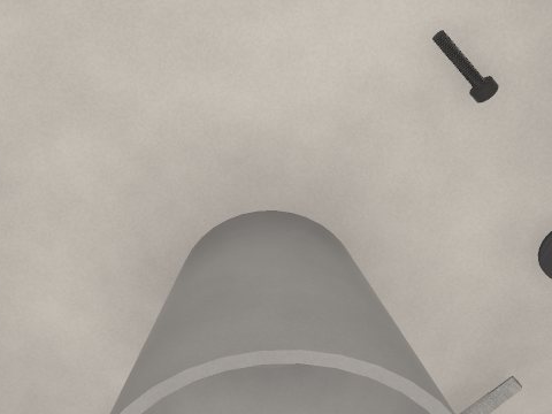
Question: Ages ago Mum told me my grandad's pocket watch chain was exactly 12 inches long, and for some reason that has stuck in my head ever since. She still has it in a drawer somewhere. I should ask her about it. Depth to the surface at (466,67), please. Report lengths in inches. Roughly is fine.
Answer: 8 inches

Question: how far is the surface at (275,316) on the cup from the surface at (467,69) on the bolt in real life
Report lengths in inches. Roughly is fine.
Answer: 4 inches

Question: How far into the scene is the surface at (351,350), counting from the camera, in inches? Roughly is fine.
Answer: 5 inches

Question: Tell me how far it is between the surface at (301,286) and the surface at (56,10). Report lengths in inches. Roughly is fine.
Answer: 4 inches

